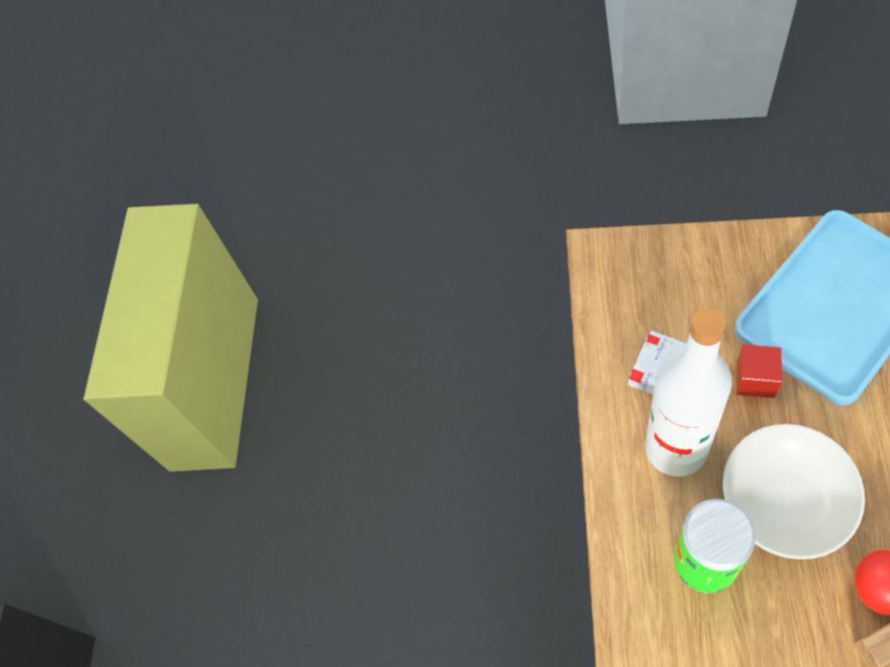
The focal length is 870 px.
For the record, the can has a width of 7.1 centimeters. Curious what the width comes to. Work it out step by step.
Actual span = 7.1 cm (given)
There's nothing to calculate: the width is 7.1 cm.
